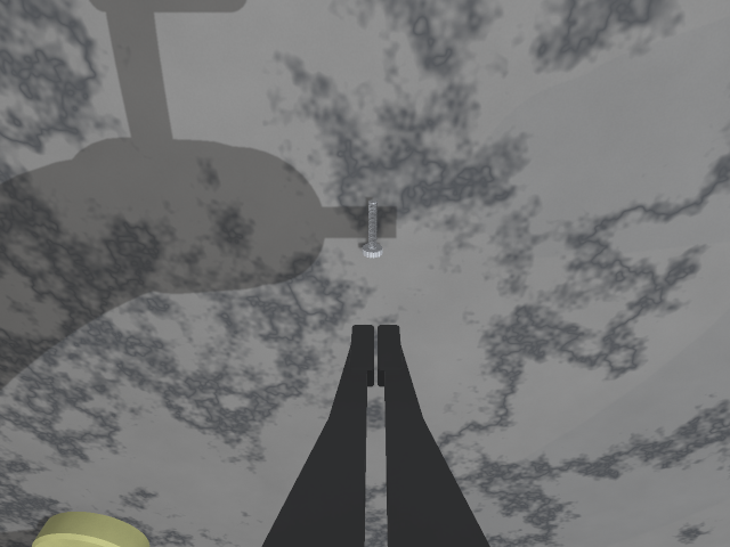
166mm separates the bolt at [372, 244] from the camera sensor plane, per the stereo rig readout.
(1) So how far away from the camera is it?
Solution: The camera is 166mm from the bolt at [372, 244].
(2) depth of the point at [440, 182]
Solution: That's 157mm.
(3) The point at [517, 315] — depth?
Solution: It's 191mm away.
